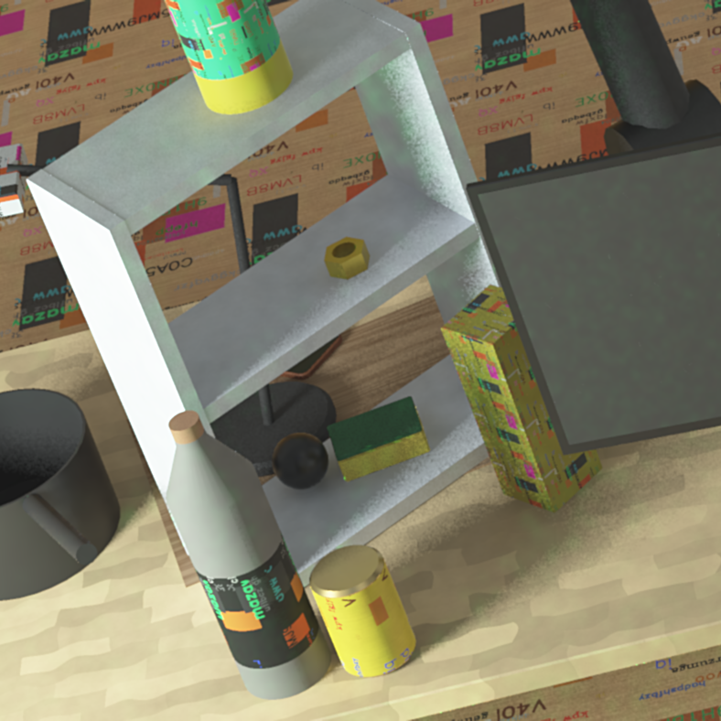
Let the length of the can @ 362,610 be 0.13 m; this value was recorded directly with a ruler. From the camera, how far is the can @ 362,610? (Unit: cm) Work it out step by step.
Real size ≈ 13.0 cm (as stated)
Opposite edges: (337, 549), (387, 673)
Size in pixels = √((387 - 337)² + (673 - 549)²) = 134 px
Focal length ≈ 4910 px
Distance = focal length · real size / size in pixels = 4910 · 13.0 / 134 = 476.3 cm
